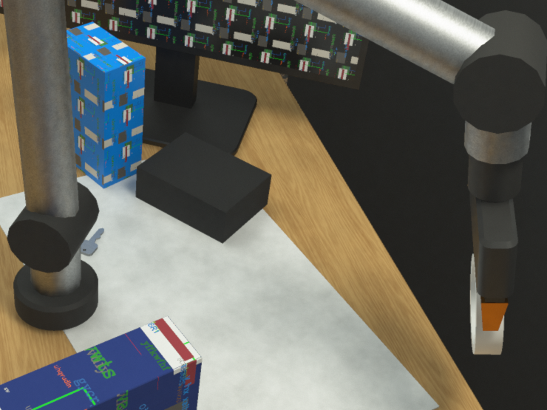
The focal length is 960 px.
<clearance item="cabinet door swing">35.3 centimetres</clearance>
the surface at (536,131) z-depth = 137.8 centimetres.
